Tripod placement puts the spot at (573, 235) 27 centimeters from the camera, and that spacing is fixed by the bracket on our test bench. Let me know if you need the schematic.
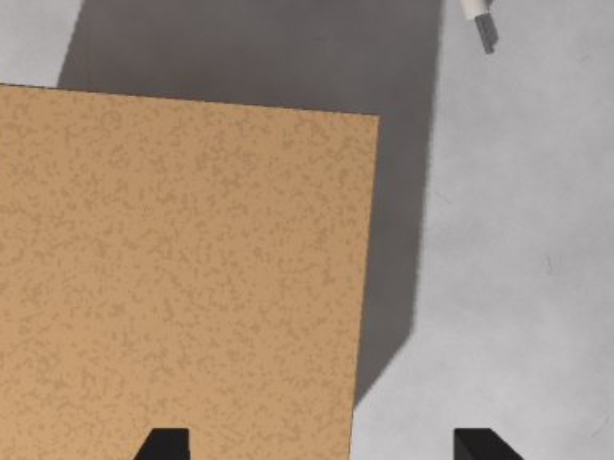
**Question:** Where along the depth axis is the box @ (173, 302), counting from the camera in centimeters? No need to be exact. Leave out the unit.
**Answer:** 20

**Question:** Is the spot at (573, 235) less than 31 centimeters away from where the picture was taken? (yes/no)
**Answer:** yes

